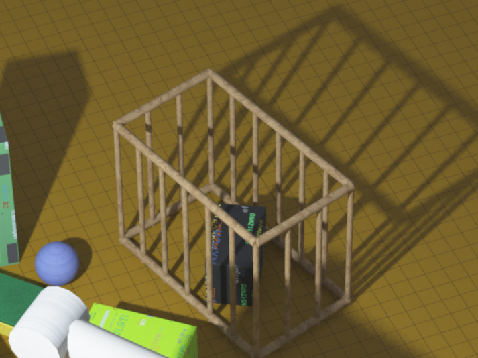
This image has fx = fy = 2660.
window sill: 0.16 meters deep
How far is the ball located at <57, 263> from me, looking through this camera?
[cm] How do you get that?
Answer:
Physical span ≈ 5.5 cm
Opposite edges: (41, 279), (72, 248)
Span in pixels = √((72 − 41)² + (279 − 248)²) = 44 px
Depth = focal length × physical span / span in pixels = 2660 × 5.5 / 44 = 332.5 cm
